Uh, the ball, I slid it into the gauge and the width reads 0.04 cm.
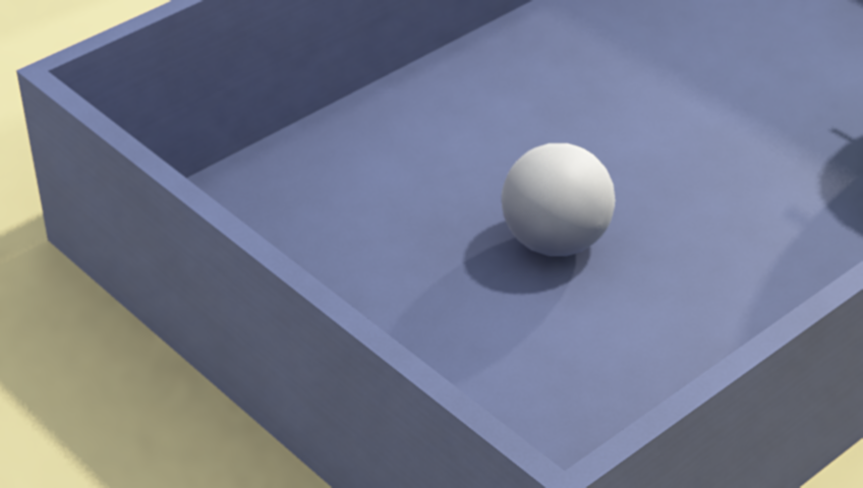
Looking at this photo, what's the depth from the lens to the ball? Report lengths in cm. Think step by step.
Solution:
0.04 cm can't be right, so I'll go by the picture.
Physical span ≈ 3.9 cm
Opposite edges: (501, 199), (614, 199)
Span in the image = 614 − 501 = 113 px
Focal length ≈ 1820 px
Distance from the camera = focal length × physical span / span in the image = 1820 × 3.9 / 113 = 62.8 cm
